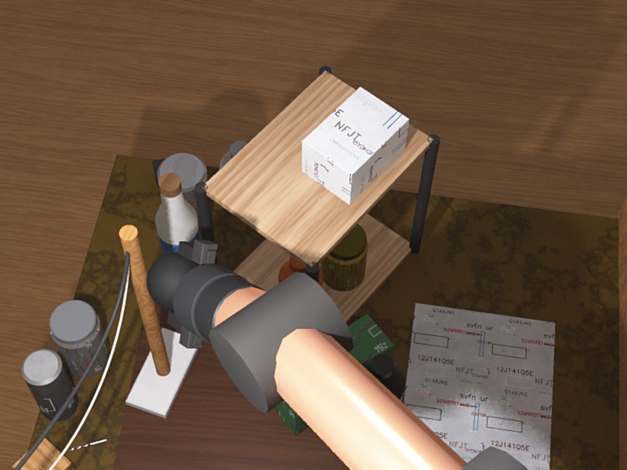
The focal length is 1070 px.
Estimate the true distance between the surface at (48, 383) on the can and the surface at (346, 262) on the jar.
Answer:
0.445 metres
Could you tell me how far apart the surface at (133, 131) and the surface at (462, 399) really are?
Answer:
1.367 metres
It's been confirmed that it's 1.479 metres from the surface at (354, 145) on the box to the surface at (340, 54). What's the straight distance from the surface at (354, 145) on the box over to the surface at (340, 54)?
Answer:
1.479 metres
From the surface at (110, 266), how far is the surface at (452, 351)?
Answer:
0.534 metres
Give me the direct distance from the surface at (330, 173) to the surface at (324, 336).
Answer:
0.396 metres
